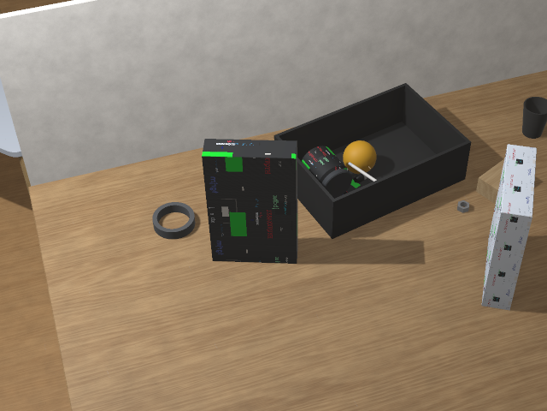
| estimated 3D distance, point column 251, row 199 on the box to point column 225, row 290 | 0.2 meters |
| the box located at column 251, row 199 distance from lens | 2 meters |
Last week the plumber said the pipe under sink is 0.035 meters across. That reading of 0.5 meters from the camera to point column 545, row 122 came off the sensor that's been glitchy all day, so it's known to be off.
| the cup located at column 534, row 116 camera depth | 2.3 meters |
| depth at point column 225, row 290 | 2.1 meters |
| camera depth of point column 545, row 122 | 2.4 meters |
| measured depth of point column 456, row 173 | 2.3 meters |
